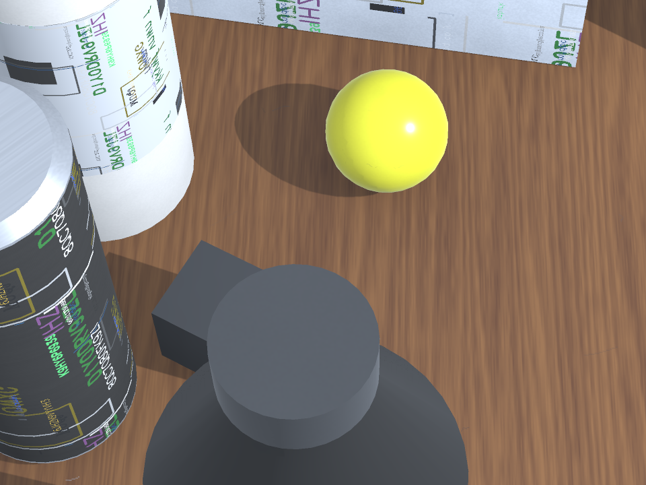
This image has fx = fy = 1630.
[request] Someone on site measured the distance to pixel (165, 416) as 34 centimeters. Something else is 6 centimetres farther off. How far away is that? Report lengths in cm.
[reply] 40 centimetres
